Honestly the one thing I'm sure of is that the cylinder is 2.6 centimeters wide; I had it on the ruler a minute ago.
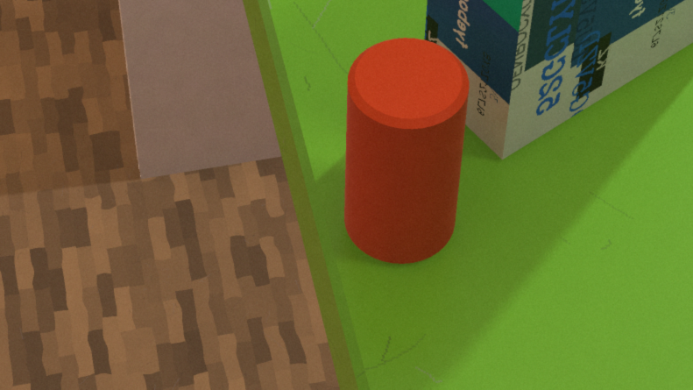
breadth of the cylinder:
2.6 centimeters
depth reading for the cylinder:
37.7 centimeters
